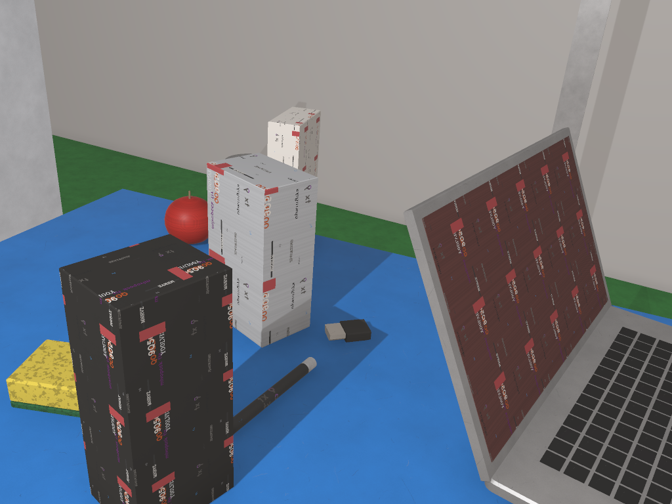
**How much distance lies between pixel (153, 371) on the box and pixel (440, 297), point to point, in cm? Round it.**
20 centimetres.

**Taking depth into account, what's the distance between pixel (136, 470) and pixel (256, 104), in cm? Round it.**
319 centimetres.

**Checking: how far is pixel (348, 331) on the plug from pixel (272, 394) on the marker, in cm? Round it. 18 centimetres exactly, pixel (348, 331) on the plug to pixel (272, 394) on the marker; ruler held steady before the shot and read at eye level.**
18 centimetres.

